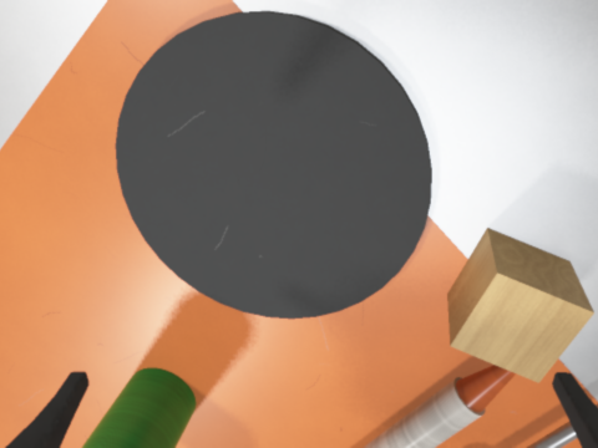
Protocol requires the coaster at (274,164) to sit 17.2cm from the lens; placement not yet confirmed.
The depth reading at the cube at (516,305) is 14.4cm.
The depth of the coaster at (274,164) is 16.7cm.
